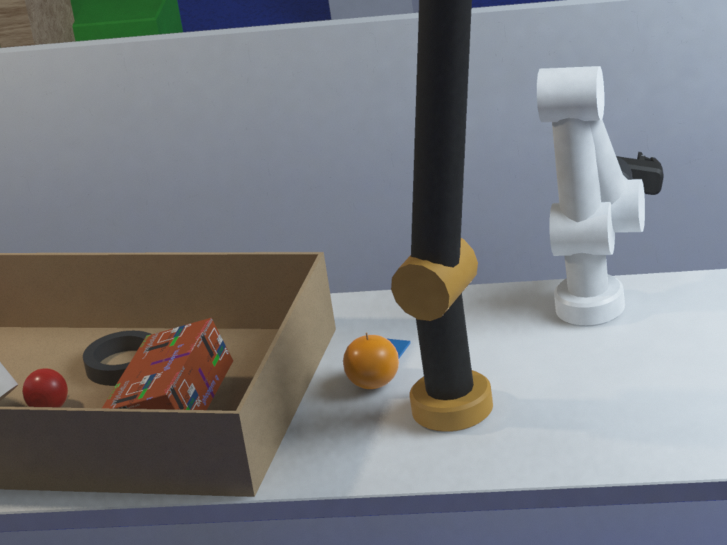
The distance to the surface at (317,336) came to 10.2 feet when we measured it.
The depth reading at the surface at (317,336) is 10.2 feet.
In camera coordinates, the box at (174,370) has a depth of 9.7 feet.
